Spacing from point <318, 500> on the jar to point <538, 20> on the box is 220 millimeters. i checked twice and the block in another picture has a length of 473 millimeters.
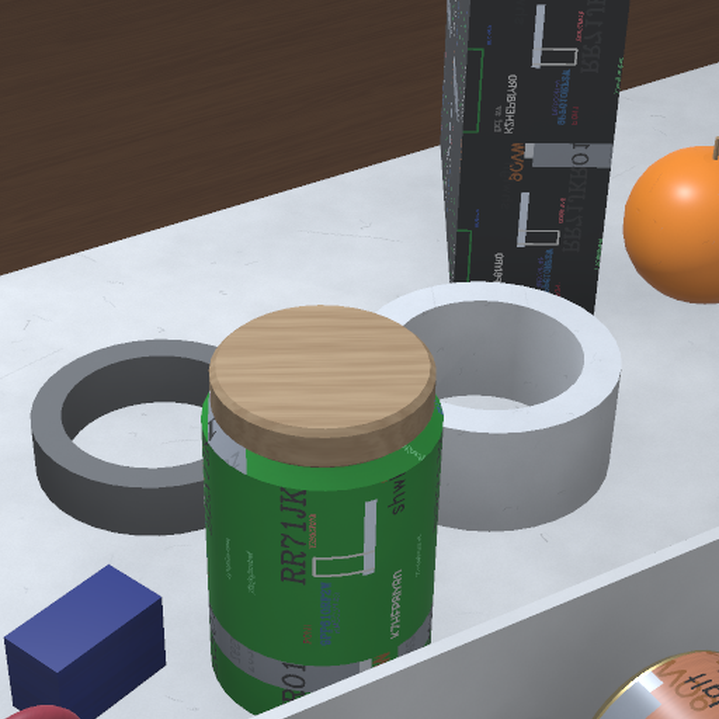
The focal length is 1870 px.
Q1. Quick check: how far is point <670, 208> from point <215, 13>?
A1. 1702 millimeters

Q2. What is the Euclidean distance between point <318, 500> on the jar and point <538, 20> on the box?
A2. 220 millimeters

